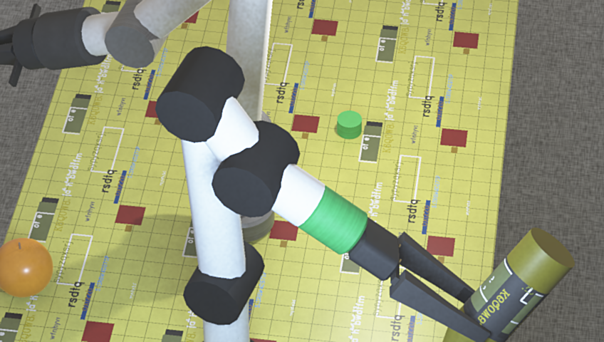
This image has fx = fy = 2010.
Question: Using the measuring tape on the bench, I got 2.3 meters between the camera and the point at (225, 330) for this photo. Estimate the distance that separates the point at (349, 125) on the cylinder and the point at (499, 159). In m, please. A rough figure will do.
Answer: 0.2 meters

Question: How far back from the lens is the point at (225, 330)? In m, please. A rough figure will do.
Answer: 2.3 meters

